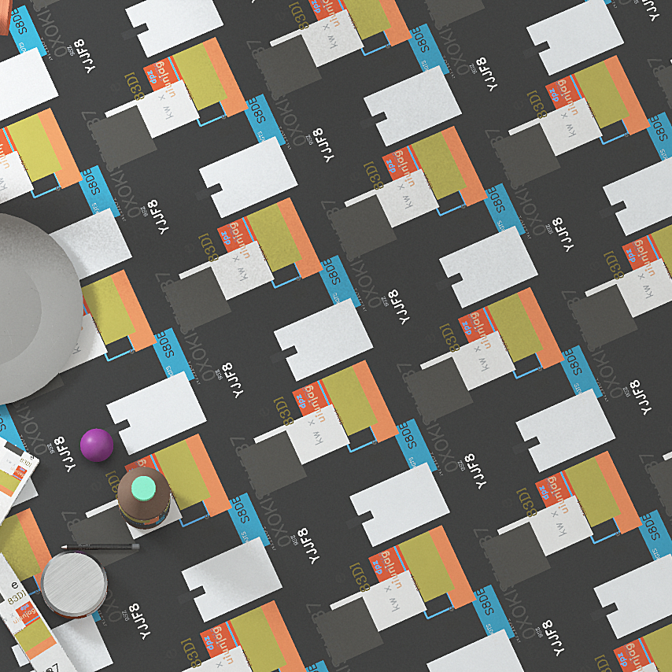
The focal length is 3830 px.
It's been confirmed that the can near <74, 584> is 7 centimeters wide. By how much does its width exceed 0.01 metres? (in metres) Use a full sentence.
It works out to 0.06 metres.
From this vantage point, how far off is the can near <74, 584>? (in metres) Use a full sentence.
Relative to the camera, the can near <74, 584> sits at a depth of 4.02 metres.
